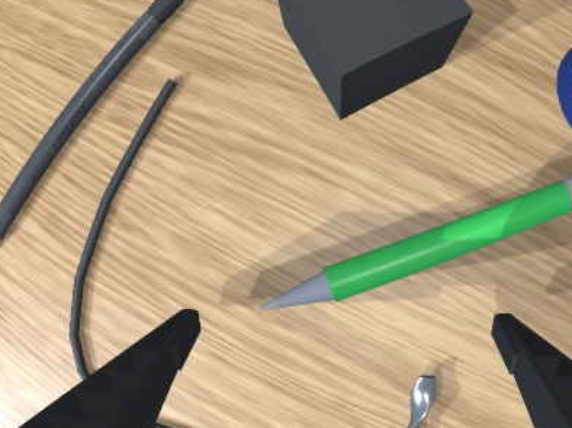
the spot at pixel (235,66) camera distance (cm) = 15.1
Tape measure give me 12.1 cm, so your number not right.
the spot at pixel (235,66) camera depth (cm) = 12.1
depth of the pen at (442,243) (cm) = 10.3
